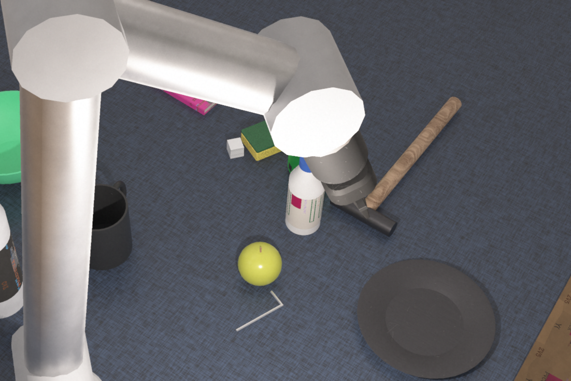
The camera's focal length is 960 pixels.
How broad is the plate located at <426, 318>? 0.2 m
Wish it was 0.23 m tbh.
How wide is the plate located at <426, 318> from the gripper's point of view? 0.2 m
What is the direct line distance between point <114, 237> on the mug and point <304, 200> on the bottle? 0.29 m
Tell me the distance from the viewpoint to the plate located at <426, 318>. 1.43 m
